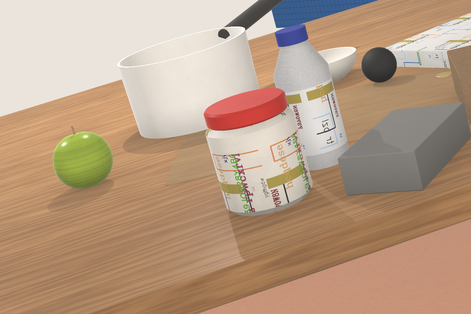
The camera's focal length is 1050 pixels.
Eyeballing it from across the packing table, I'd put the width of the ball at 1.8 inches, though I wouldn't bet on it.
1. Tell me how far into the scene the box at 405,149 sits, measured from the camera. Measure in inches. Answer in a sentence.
The camera depth at the box at 405,149 is 34.4 inches.
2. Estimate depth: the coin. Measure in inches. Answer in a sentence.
The distance from the camera to the coin is 48.1 inches.
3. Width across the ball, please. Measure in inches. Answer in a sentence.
The span of the ball from edge to edge is 1.6 inches.
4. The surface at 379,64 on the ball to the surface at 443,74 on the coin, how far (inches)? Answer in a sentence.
A string stretched from the surface at 379,64 on the ball to the surface at 443,74 on the coin would measure 3.1 inches.
